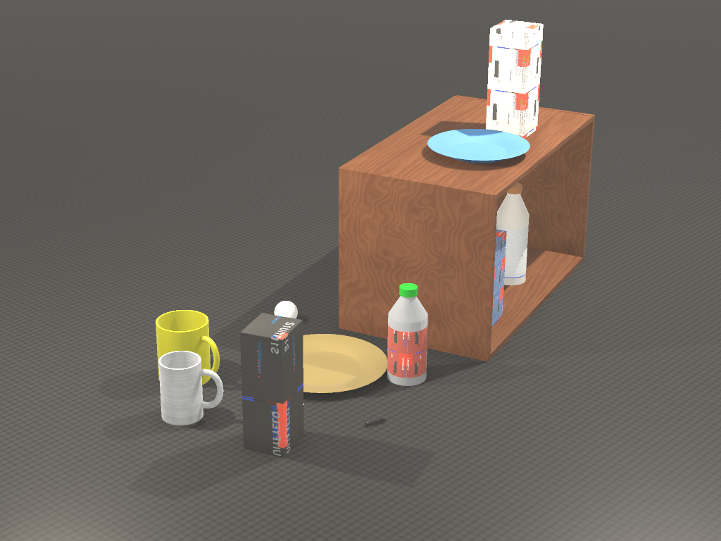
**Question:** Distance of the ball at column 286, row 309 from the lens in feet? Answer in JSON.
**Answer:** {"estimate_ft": 8.4}

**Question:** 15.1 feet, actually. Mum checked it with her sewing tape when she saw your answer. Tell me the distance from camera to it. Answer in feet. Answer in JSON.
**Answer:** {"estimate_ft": 15.1}

